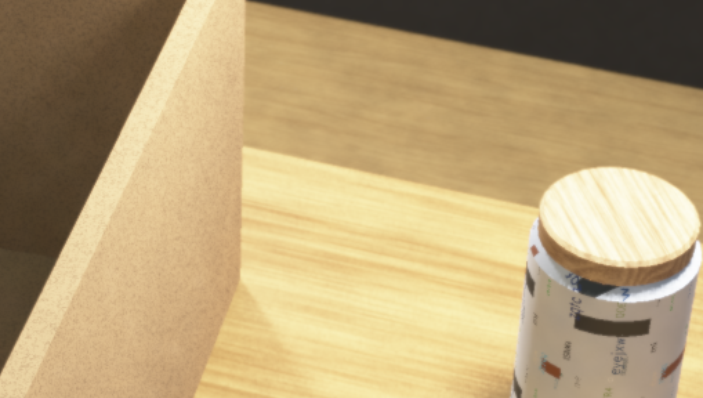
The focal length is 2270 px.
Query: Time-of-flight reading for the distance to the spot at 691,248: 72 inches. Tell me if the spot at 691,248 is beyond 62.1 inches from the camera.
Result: yes
